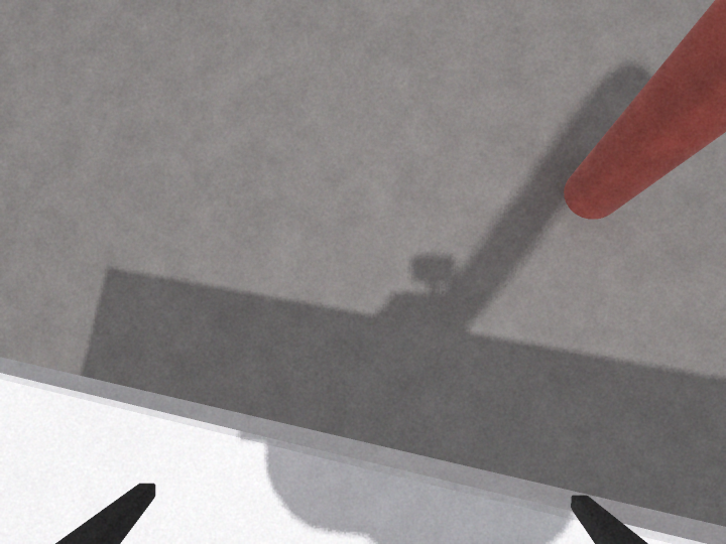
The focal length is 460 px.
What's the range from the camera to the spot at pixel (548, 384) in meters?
~0.728 metres
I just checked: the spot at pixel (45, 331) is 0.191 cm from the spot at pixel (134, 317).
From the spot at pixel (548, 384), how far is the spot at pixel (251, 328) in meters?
~0.511 metres
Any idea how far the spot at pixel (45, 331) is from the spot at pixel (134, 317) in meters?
About 0.191 metres, going by the photo. Is 0.191 cm a typo?
